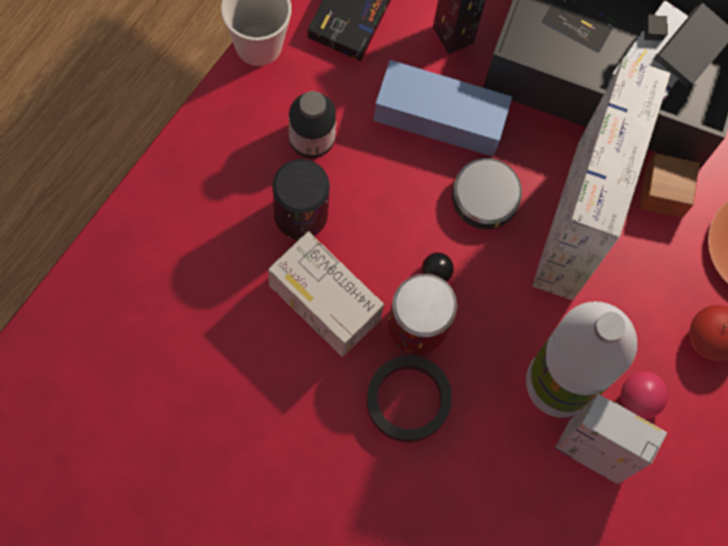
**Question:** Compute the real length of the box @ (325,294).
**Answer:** About 0.4 feet

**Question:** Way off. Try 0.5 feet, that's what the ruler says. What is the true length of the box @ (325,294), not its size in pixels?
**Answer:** 0.5 feet

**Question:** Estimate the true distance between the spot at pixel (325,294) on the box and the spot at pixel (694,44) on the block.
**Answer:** About 2.1 feet

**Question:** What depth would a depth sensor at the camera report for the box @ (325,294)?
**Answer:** About 6.7 feet

